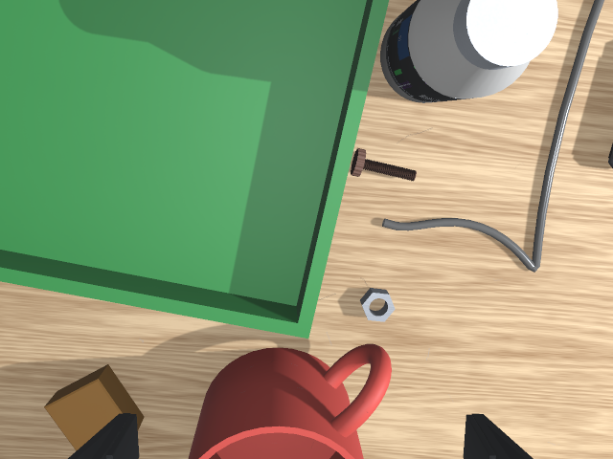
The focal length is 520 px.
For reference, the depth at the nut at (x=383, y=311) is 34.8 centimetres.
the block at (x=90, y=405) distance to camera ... 33.4 centimetres
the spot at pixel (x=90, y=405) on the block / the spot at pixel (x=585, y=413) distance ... 34.9 centimetres
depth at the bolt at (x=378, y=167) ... 32.2 centimetres
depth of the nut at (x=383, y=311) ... 34.8 centimetres
